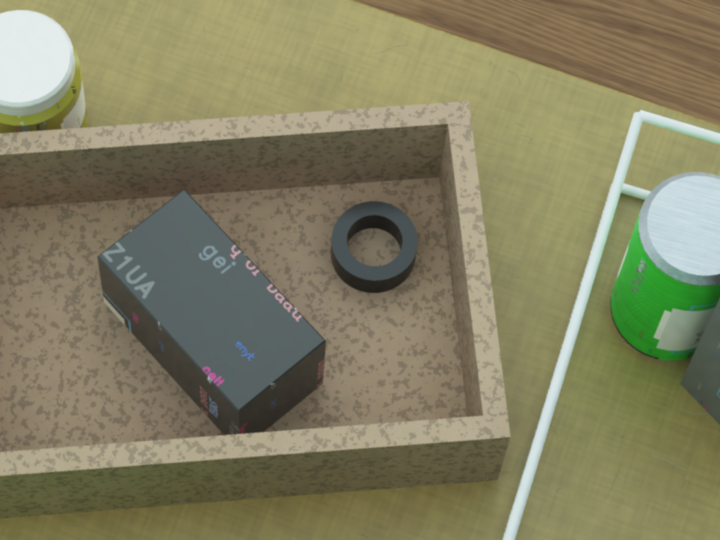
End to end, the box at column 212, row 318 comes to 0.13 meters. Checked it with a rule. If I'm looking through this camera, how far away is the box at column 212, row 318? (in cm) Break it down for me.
Real size ≈ 13.0 cm (from the question)
Edges: (132, 229), (292, 407)
Apparent size = √((292 - 132)² + (407 - 229)²) = 239 px
Focal length ≈ 2480 px
Distance from the camera = focal length × real size / apparent size = 2480 × 13.0 / 239 = 134.9 cm
